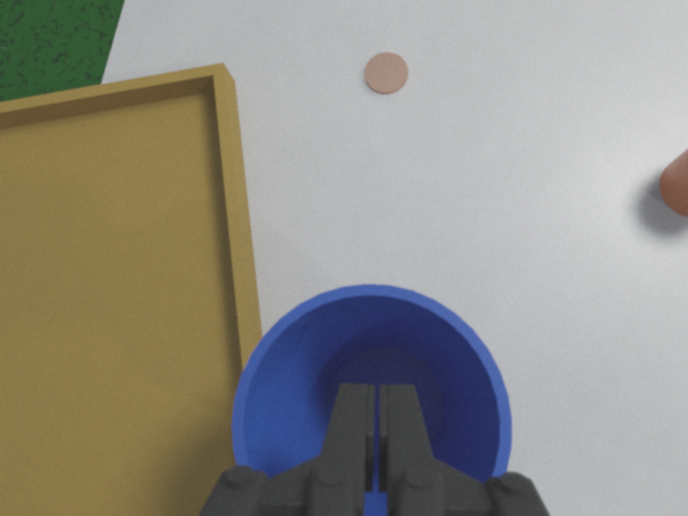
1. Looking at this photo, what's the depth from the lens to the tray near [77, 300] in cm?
25.2 cm
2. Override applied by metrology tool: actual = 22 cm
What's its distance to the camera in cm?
22 cm
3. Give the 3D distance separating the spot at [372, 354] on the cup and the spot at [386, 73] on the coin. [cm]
10.3 cm
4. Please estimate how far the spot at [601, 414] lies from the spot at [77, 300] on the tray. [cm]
18.6 cm
